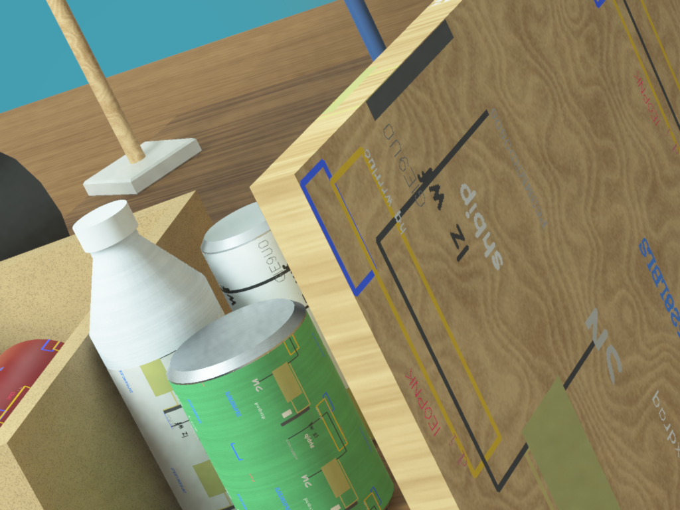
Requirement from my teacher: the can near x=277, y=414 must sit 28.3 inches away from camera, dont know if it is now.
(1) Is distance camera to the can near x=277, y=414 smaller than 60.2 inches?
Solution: yes
